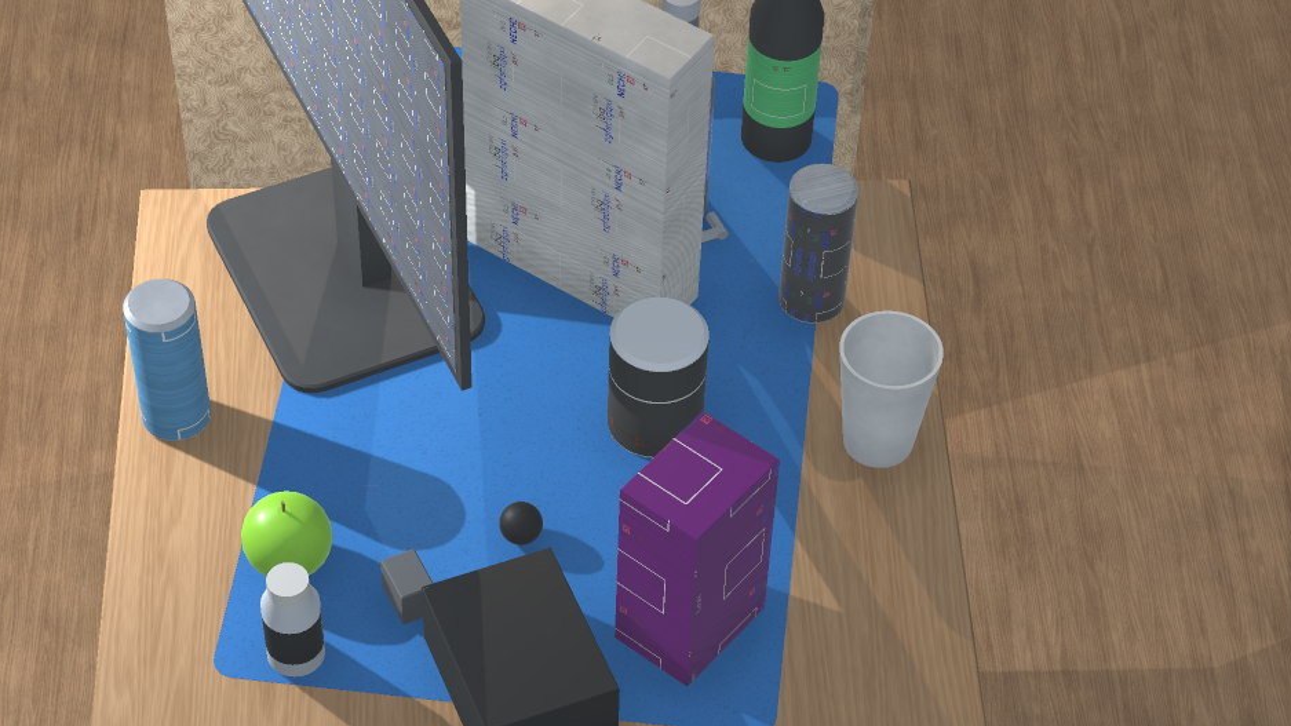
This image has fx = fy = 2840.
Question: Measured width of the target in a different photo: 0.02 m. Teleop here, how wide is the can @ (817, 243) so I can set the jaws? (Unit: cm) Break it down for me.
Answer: Depth ≈ 219.7 cm
Endpoints: (784, 239), (851, 247)
Size in pixels = √((851 - 784)² + (247 - 239)²) = 67 px
Physical size = depth × size in pixels / focal length = 219.7 × 67 / 2840 = 5.2 cm
